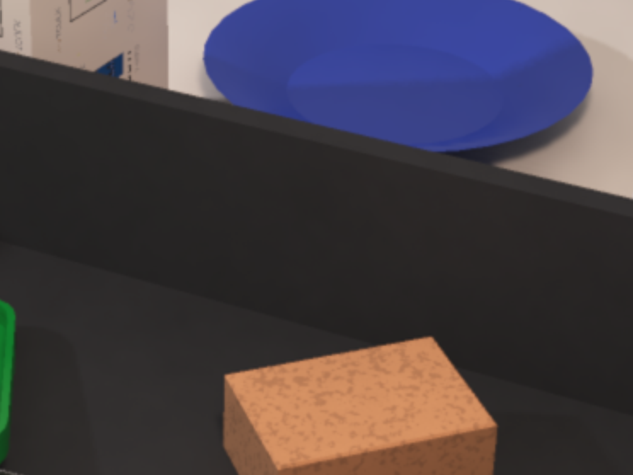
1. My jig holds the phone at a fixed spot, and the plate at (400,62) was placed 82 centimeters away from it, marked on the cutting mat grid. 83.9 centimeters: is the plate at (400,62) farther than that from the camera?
No
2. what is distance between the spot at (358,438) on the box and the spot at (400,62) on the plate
It comes to 29.3 centimeters.
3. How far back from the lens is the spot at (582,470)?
Depth: 59.3 centimeters.
